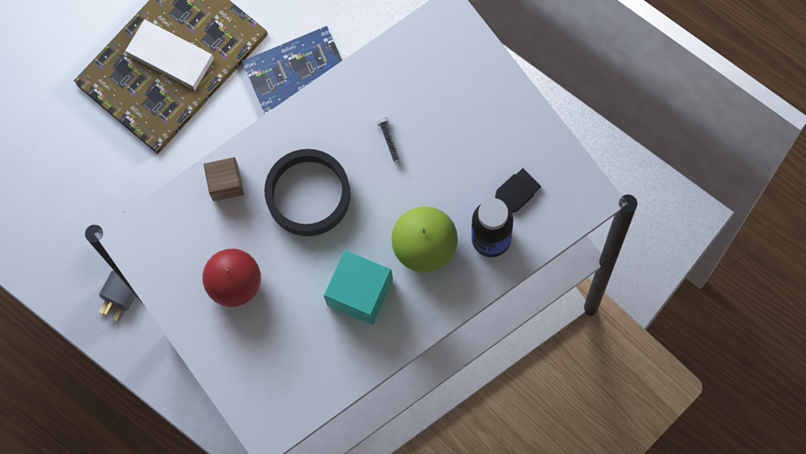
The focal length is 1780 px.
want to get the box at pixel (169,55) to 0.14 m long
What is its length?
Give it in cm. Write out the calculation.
Depth ≈ 255.9 cm
Edge pixels: (134, 36), (204, 73)
Size in pixels = √((204 - 134)² + (73 - 36)²) = 79 px
Actual size = depth × size in pixels / focal length = 255.9 × 79 / 1780 = 11.4 cm
